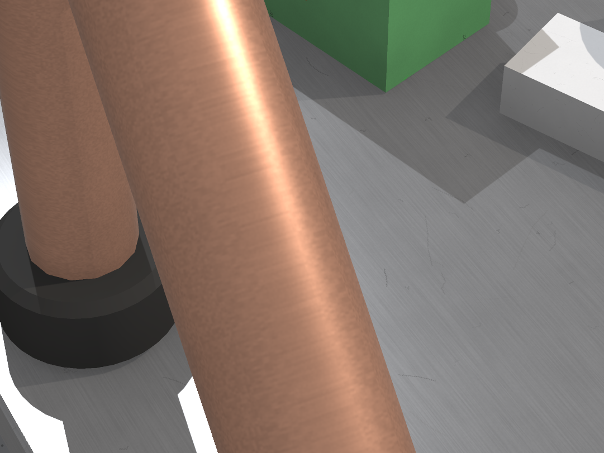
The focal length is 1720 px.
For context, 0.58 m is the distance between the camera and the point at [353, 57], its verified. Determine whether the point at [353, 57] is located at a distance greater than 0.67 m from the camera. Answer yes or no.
no

